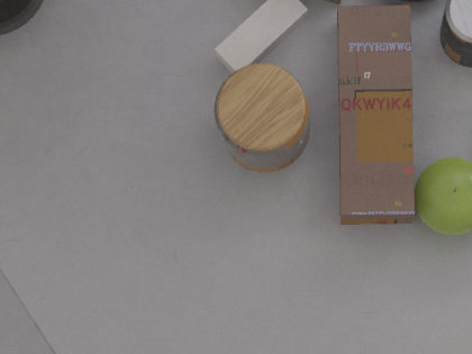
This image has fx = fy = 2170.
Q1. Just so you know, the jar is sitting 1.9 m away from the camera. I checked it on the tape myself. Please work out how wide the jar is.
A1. 0.08 m

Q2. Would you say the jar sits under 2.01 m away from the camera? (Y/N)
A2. Y

